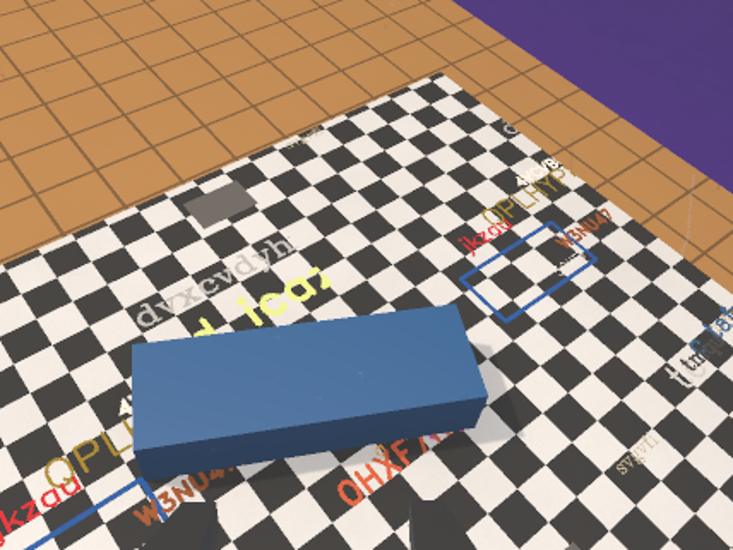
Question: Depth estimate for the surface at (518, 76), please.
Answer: 0.305 m

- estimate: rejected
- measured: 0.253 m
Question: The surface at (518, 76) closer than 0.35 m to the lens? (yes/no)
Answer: Yes

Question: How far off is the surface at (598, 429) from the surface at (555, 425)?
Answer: 0.01 m

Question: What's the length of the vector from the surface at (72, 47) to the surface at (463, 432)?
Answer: 0.185 m

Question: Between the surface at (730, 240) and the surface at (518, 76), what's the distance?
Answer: 0.091 m

